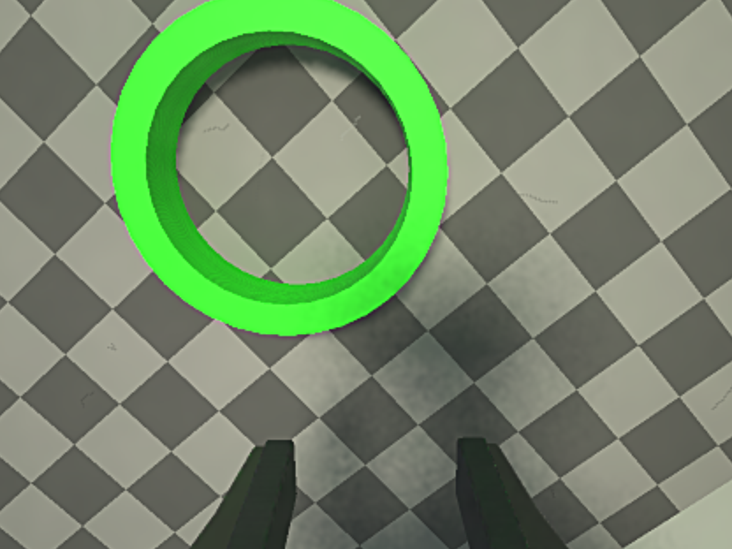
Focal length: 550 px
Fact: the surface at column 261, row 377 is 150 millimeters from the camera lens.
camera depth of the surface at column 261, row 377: 150 millimeters
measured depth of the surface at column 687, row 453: 152 millimeters
